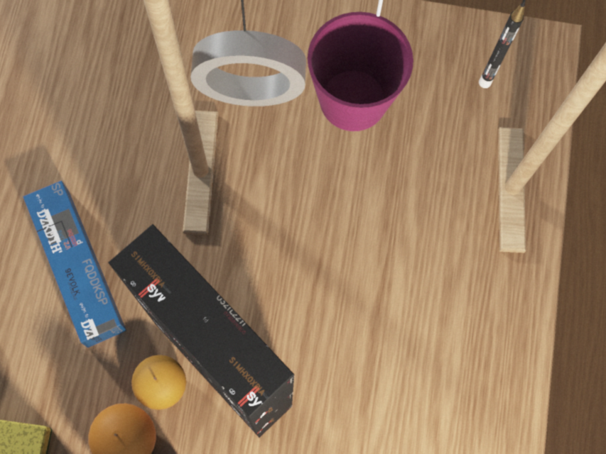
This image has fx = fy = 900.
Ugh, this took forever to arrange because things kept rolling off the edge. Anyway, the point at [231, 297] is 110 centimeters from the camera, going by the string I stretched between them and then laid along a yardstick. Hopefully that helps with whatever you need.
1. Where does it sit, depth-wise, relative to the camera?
110 centimeters
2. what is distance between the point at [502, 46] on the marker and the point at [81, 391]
62.8 centimeters
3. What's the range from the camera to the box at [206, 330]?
78.4 centimeters
